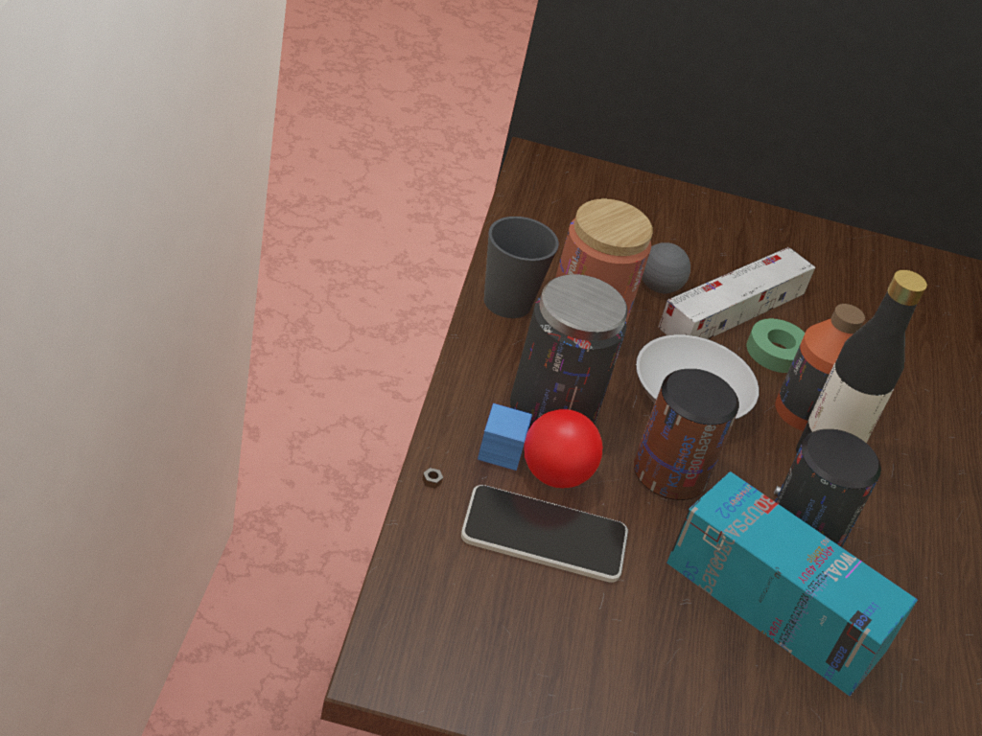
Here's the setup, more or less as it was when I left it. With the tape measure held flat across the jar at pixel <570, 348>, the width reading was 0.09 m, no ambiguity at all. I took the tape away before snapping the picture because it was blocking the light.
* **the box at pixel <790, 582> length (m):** 0.21
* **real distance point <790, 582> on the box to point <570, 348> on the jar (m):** 0.3
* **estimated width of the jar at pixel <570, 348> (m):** 0.09
